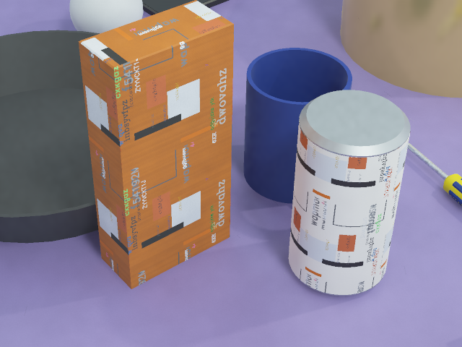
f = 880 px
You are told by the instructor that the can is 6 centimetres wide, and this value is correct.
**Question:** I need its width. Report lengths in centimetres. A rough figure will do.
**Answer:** The true width of the can is 6 centimetres.

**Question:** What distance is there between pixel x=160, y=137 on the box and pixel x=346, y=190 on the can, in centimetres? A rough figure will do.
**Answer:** The direct distance between pixel x=160, y=137 on the box and pixel x=346, y=190 on the can works out to 11 centimetres.

